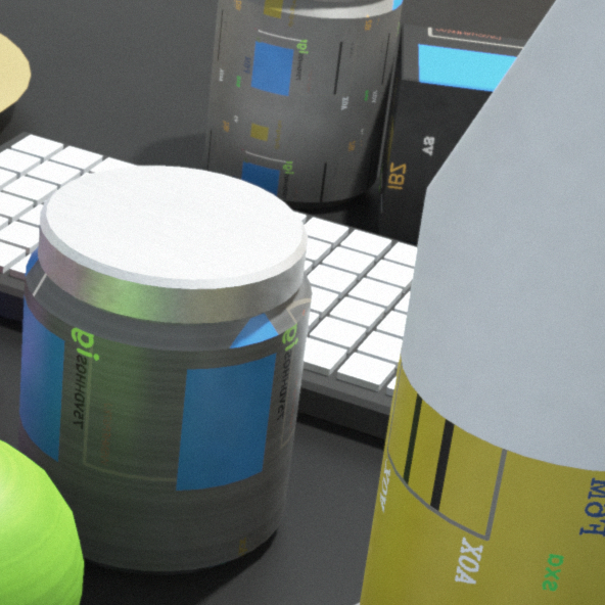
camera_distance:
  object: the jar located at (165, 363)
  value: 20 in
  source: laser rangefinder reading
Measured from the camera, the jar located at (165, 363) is 20 in away.
